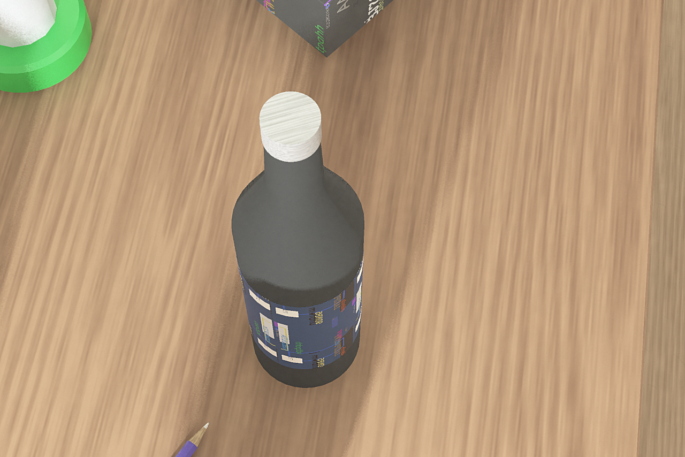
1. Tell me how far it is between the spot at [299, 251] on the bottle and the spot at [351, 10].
0.333 m
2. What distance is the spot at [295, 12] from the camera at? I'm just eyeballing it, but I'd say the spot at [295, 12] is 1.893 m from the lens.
0.941 m
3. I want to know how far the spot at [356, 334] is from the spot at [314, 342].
0.055 m
